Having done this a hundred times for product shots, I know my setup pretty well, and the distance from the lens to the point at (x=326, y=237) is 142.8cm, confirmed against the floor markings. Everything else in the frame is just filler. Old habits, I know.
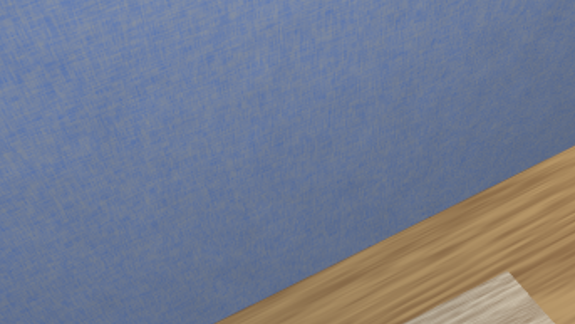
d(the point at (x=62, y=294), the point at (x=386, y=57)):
70.4cm
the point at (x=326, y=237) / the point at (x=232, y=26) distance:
64.2cm
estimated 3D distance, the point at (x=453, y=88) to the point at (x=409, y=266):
76.2cm
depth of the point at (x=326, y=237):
142.8cm
